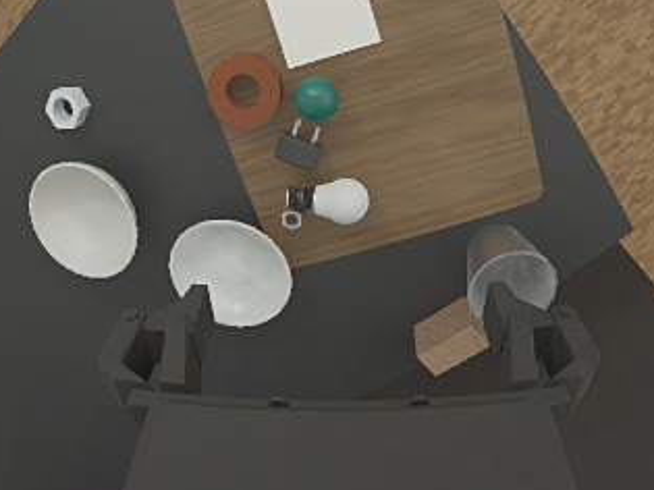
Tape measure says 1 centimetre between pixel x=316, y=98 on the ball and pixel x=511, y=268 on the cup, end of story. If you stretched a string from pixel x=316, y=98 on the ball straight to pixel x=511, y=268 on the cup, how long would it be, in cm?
That 1 centimetre doesn't fit this picture. I'd estimate 26.9 centimetres.
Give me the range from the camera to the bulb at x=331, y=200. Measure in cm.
46.1 centimetres from the camera.
